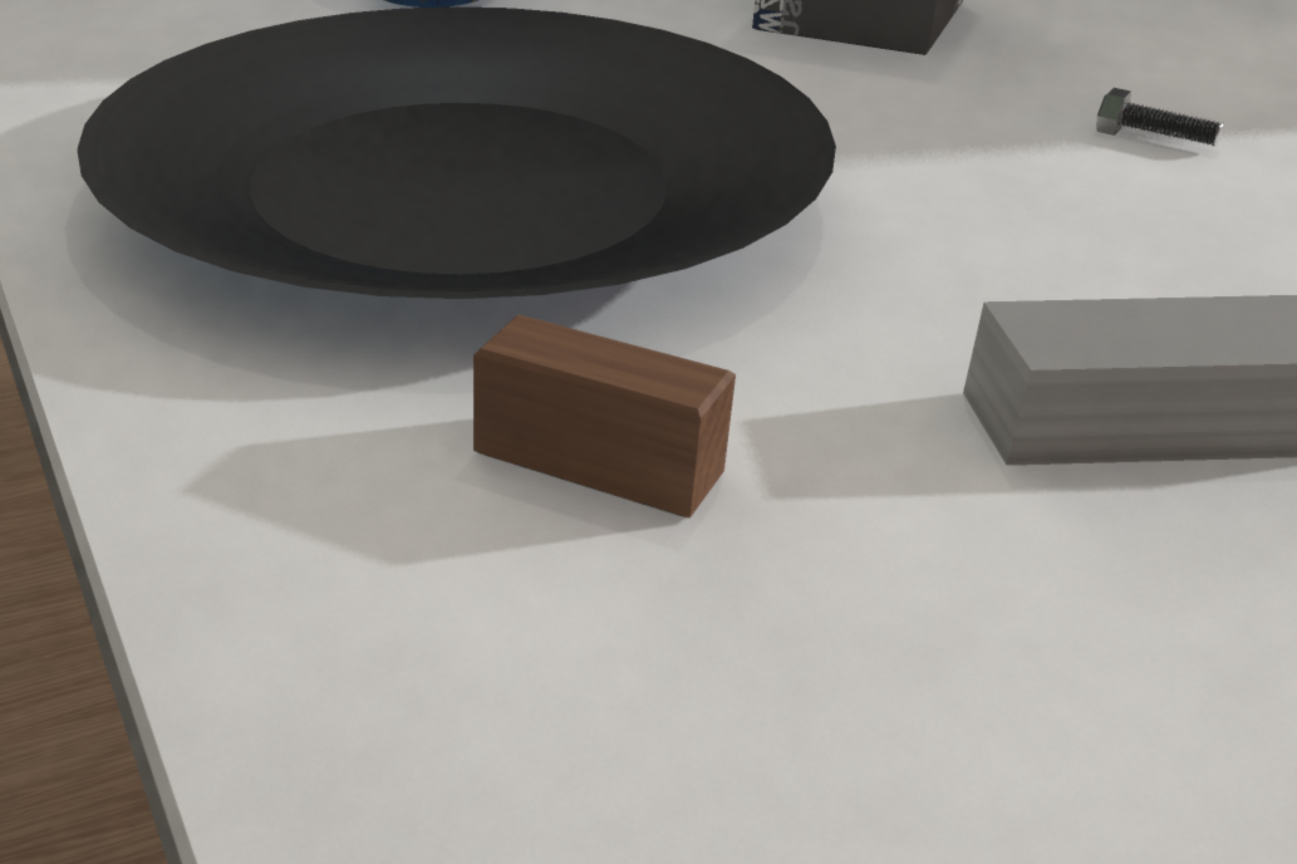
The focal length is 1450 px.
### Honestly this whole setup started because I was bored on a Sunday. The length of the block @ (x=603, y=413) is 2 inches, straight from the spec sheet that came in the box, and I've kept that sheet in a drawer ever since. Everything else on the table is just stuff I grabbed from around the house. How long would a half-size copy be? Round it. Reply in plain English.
It works out to 1 inch.

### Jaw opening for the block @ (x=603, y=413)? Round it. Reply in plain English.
1 inch

